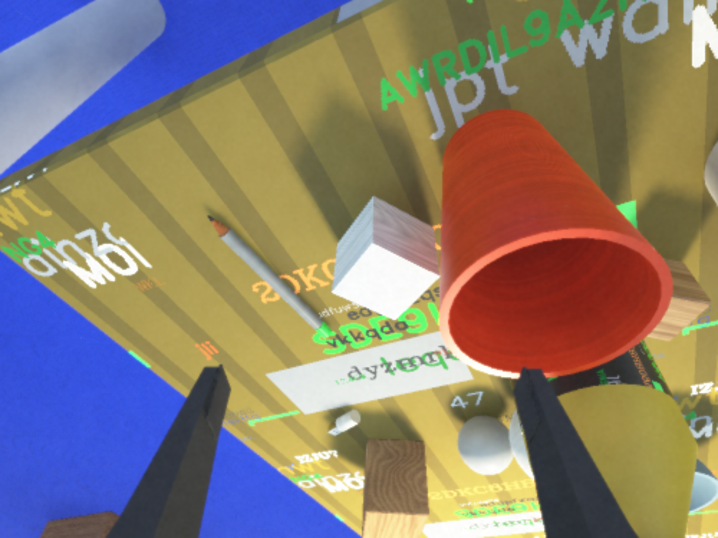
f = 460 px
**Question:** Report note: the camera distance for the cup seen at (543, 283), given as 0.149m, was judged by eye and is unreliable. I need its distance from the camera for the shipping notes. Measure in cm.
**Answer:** roughly 18.9 centimeters

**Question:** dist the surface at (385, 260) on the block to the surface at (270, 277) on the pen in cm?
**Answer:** roughly 8.3 centimeters

